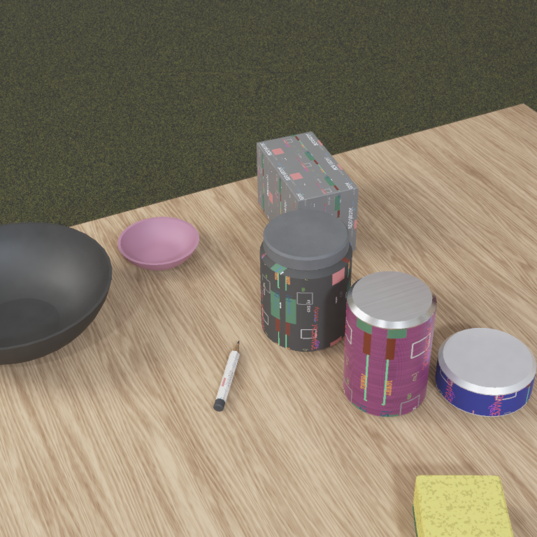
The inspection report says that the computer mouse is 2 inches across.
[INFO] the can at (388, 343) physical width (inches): 2.8
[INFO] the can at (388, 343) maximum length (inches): 5
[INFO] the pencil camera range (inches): 34.4
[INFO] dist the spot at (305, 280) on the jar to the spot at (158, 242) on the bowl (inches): 9.8
